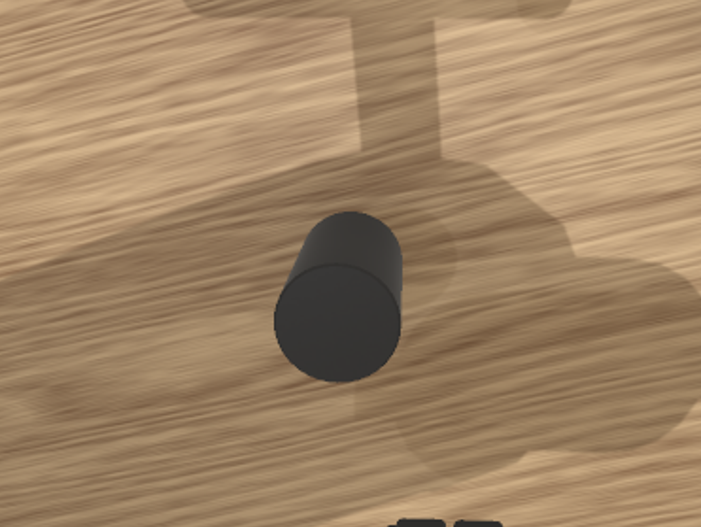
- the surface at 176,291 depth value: 174 mm.
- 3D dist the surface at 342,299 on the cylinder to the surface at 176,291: 55 mm.
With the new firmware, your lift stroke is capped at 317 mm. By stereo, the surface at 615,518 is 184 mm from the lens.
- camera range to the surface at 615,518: 184 mm.
